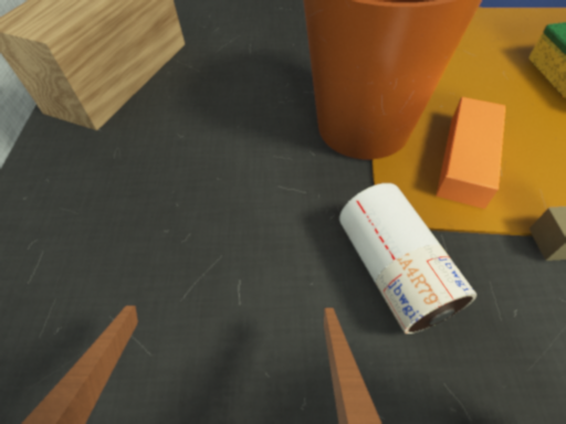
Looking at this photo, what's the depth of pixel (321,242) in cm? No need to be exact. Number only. 20
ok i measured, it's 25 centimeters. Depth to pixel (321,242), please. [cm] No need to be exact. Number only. 25
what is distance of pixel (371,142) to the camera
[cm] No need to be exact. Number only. 27
